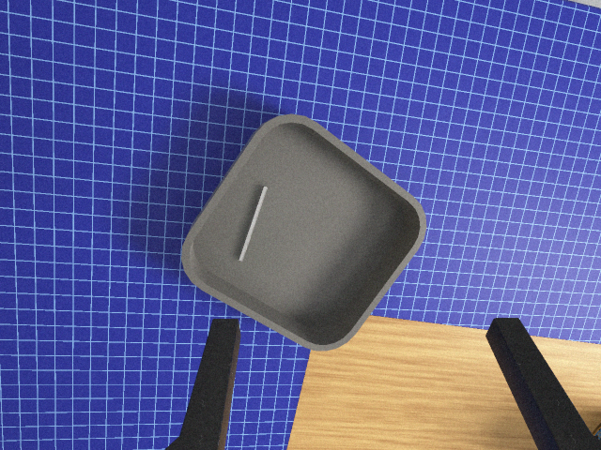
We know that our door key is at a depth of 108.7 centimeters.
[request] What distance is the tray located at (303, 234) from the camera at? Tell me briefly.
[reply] In camera coordinates, the tray located at (303, 234) has a depth of 24.4 centimeters.
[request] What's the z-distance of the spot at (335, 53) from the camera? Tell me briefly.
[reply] The spot at (335, 53) has a depth from the camera of 22.6 centimeters.
